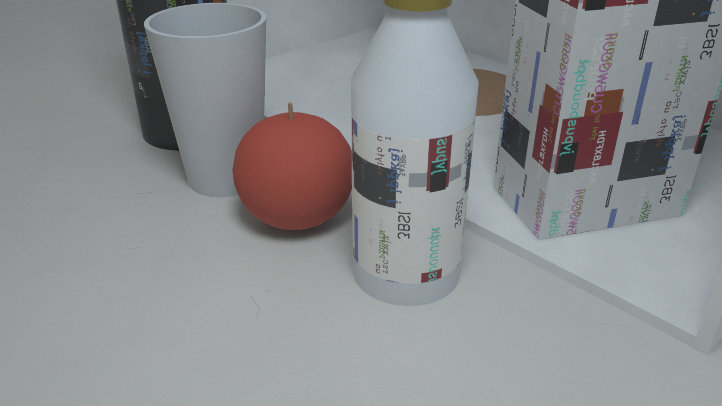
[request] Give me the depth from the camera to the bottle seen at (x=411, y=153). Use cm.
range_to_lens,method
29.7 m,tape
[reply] About 29.7 cm, going by the photo. Is 29.7 m a typo?
